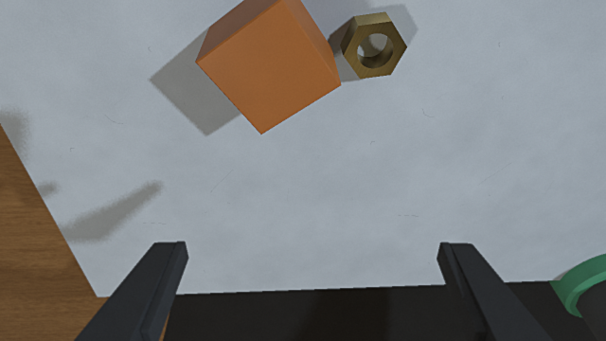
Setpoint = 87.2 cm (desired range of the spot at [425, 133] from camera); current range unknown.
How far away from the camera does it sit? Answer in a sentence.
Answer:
The distance between the lens and the spot at [425, 133] is 28.4 cm.
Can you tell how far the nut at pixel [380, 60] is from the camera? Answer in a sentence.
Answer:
The camera sees the nut at pixel [380, 60] at a depth of 23.8 cm.
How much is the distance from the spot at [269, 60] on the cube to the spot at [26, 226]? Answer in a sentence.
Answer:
The Euclidean distance from the spot at [269, 60] on the cube to the spot at [26, 226] measures 167 cm.
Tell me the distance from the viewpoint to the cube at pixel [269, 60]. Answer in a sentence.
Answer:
The cube at pixel [269, 60] has a depth from the camera of 19.1 cm.
